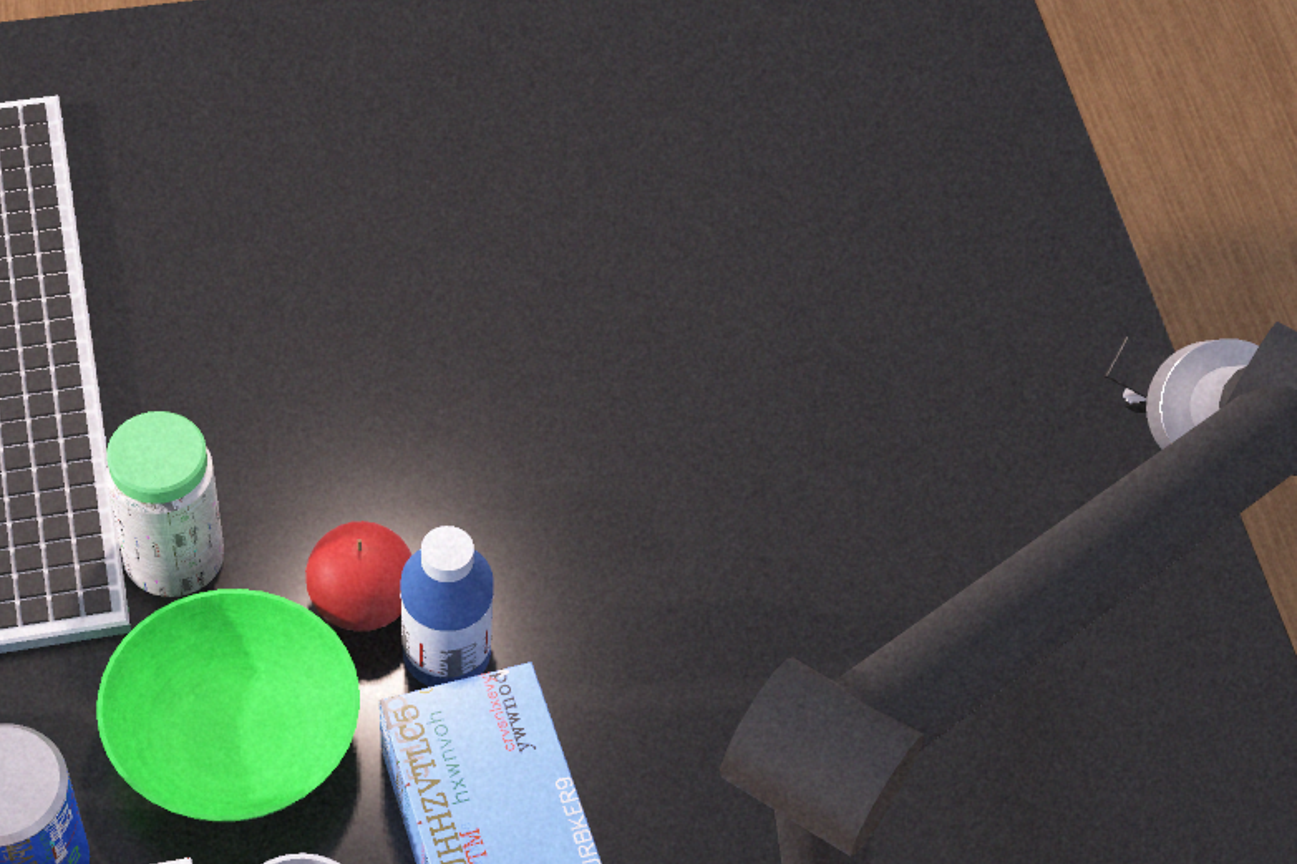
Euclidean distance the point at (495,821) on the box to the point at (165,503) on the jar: 0.9 feet.
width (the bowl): 0.5 feet.
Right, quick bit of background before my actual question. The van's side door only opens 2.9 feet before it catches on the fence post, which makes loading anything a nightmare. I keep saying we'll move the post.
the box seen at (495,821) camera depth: 4.6 feet.
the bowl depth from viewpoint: 4.9 feet.
